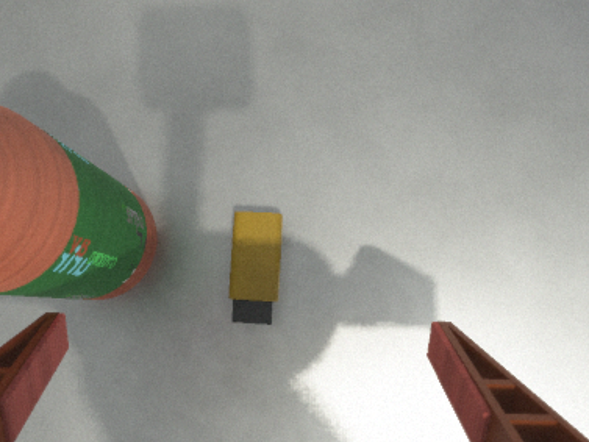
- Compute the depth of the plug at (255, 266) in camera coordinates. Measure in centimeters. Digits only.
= 21
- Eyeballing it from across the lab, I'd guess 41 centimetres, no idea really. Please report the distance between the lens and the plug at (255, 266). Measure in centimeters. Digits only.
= 21
